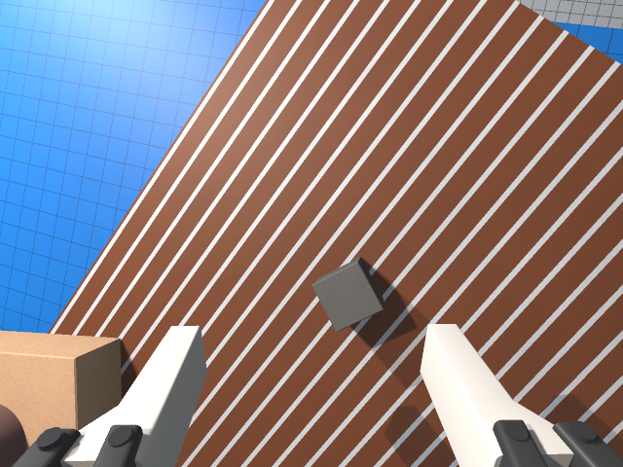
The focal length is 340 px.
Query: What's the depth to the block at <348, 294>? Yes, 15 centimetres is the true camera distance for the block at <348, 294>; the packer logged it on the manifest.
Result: 15 centimetres
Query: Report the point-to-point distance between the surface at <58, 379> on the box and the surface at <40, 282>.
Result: Approx. 7.2 centimetres
